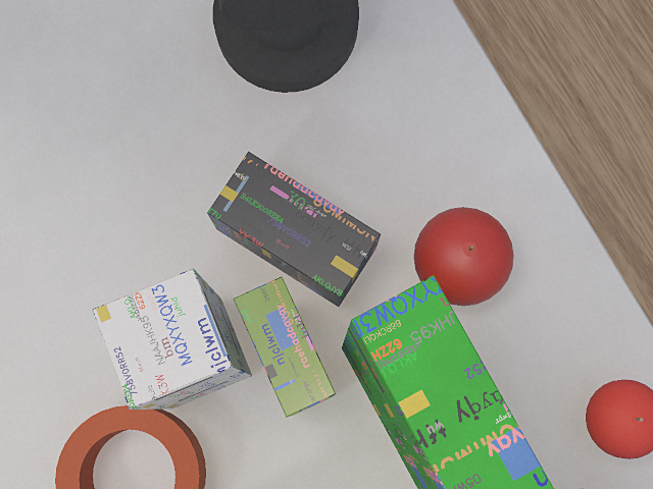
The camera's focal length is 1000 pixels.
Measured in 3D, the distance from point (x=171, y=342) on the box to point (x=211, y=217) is 167 mm.
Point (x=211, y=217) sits 801 mm from the camera.
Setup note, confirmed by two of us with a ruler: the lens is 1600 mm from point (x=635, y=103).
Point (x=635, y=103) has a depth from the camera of 1600 mm.
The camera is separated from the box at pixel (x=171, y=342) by 645 mm.
